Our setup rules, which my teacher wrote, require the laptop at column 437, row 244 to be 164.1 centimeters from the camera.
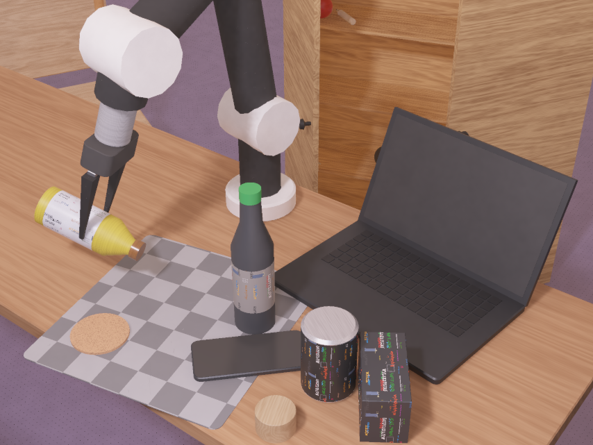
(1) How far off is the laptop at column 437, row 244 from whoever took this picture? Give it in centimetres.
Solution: roughly 138.3 centimeters
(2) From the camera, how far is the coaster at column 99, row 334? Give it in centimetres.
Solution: roughly 125.5 centimeters
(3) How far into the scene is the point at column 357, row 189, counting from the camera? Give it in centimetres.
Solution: roughly 281.5 centimeters
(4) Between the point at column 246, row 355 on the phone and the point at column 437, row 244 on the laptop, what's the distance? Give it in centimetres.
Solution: roughly 37.1 centimeters
